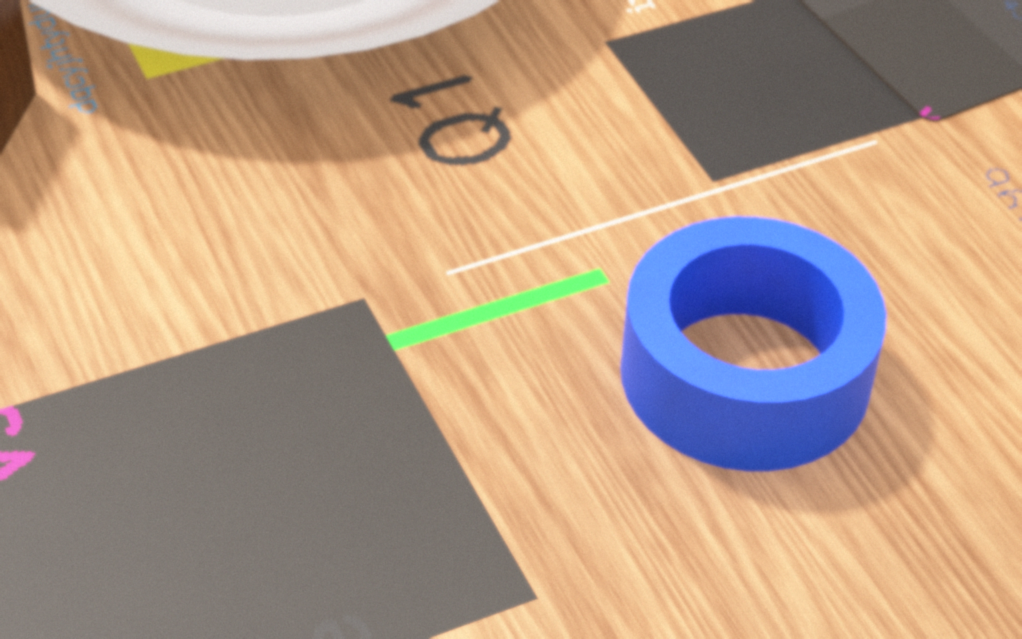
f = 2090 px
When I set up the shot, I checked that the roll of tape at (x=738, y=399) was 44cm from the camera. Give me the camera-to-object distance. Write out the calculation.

Depth = 44.0 cm (as stated)
There's nothing to calculate: the depth is 44.0 cm.
